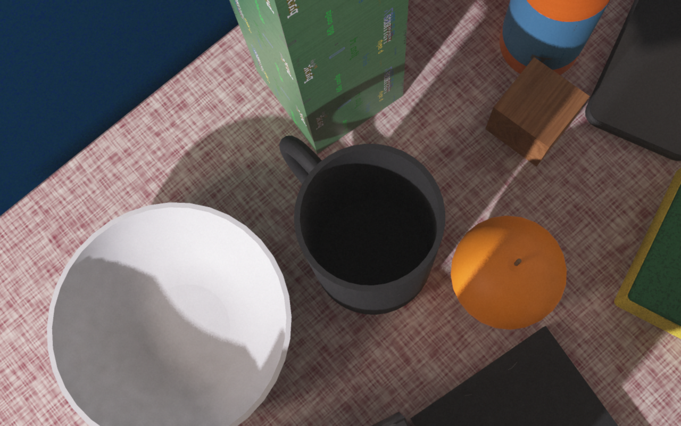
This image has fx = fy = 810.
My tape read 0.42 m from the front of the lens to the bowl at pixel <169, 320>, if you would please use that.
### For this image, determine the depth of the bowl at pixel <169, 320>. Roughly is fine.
The depth is 0.42 m.

